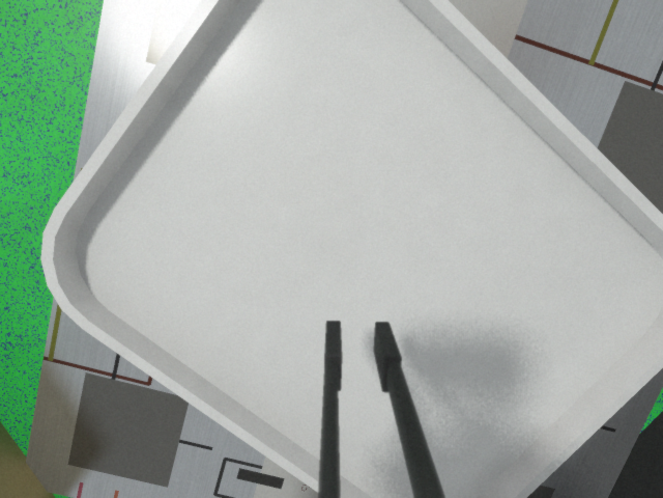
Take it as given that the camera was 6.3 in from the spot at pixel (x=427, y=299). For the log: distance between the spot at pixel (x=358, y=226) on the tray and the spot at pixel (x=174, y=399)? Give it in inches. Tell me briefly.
It comes to 4.7 in.
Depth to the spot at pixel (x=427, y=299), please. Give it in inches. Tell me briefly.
6.3 in, as you mentioned.
